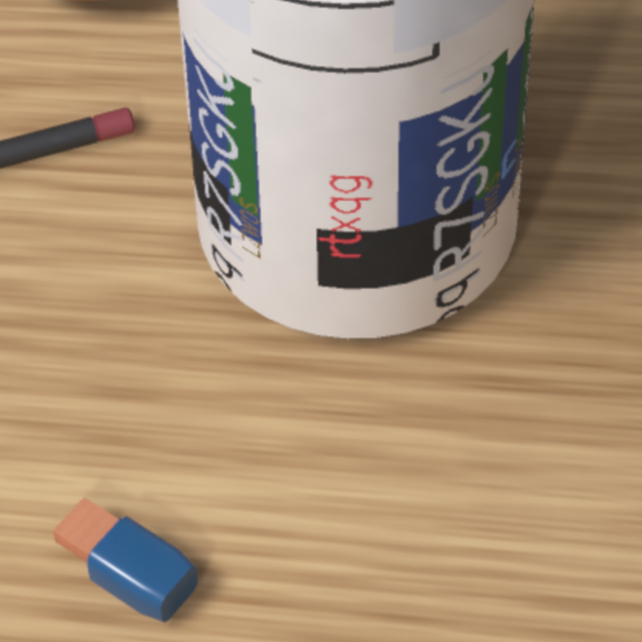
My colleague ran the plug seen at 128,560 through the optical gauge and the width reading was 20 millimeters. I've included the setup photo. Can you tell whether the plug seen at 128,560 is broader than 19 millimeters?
Yes
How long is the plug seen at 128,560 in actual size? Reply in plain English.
The overall length of the plug seen at 128,560 works out to 41 millimeters.
